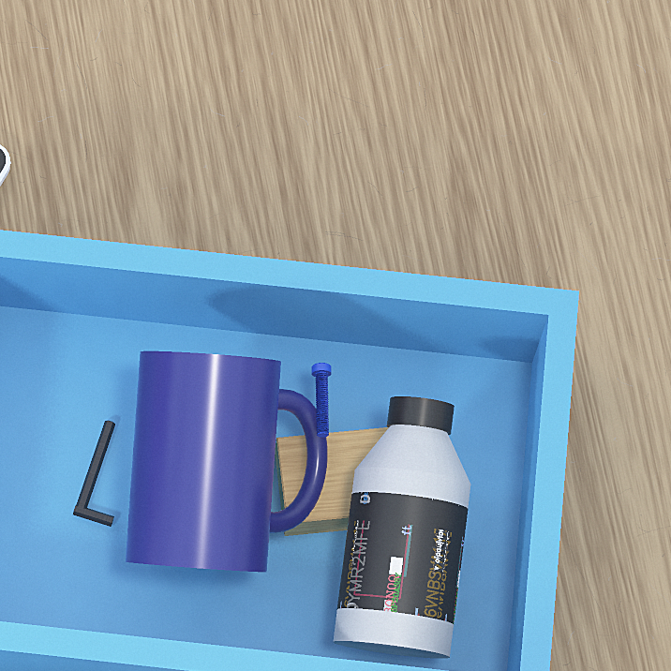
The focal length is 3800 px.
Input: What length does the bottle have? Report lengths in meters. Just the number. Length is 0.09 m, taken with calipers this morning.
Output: 0.09
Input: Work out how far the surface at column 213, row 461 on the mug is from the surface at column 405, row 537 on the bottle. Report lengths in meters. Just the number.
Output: 0.07
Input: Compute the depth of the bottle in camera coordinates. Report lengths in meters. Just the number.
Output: 1.31
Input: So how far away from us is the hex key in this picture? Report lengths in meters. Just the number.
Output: 1.37
